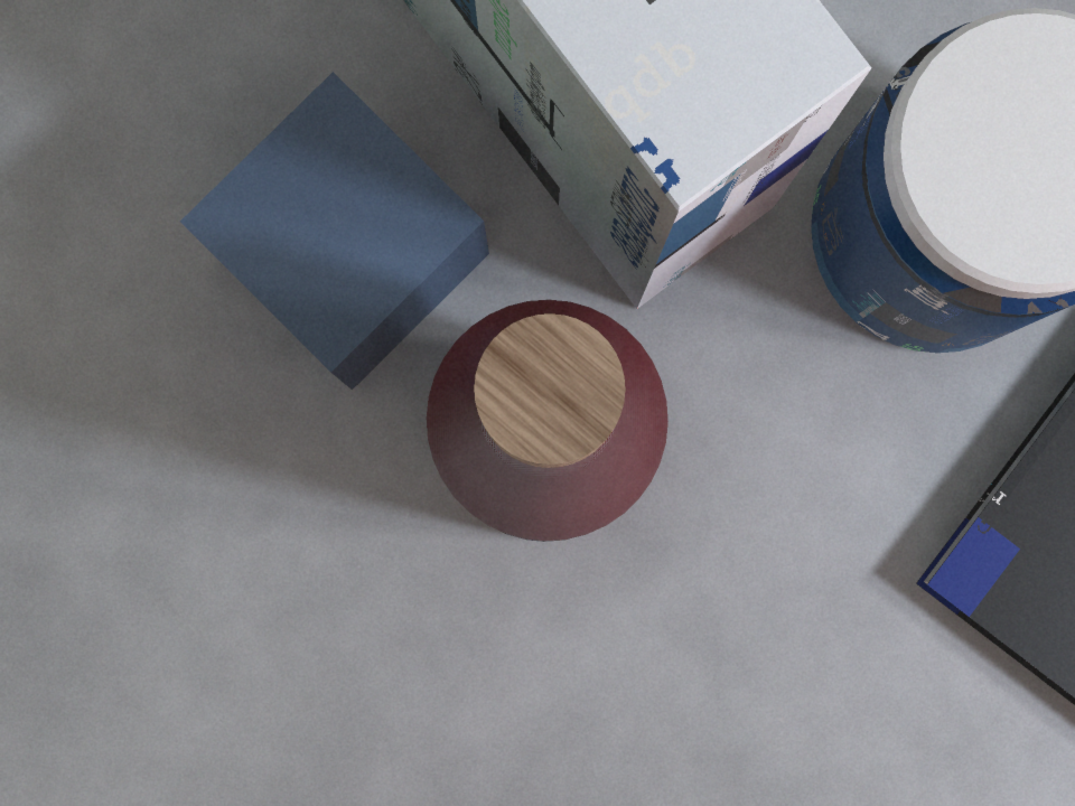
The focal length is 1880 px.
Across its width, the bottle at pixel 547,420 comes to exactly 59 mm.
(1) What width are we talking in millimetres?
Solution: 59
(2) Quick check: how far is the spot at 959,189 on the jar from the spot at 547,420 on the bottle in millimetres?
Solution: 162
